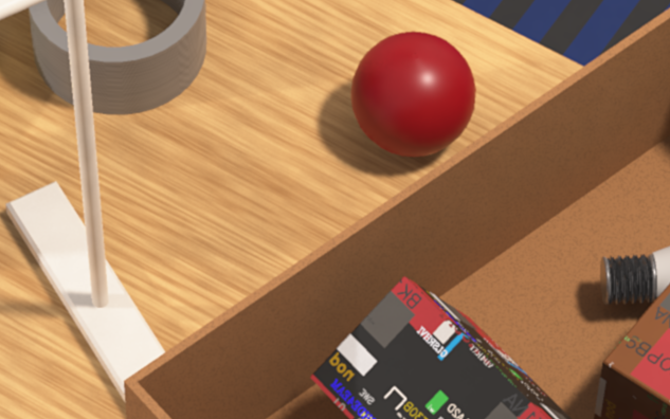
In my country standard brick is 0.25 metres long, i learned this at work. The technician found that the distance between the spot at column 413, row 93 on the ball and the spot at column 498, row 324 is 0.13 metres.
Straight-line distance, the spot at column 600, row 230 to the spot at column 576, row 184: 0.03 metres.
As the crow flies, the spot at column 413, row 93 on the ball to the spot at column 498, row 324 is 0.13 metres.
